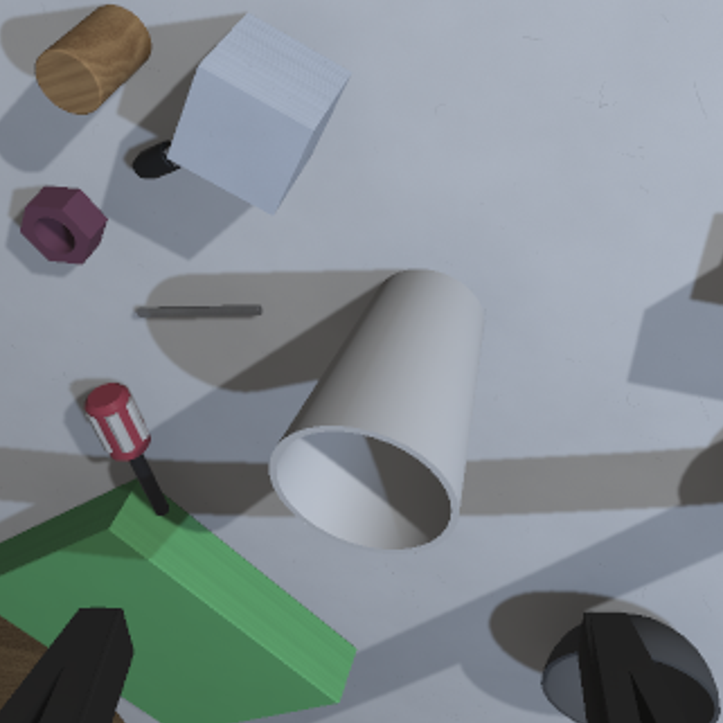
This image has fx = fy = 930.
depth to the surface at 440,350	375 mm.
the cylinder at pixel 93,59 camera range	343 mm.
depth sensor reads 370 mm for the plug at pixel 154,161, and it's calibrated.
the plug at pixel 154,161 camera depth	370 mm.
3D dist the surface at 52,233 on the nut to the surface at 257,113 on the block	158 mm.
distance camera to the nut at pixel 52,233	421 mm.
